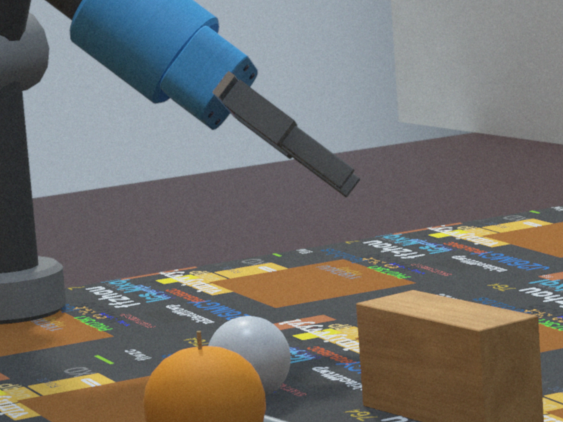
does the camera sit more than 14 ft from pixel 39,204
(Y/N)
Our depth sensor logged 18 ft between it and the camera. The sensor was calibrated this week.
Y
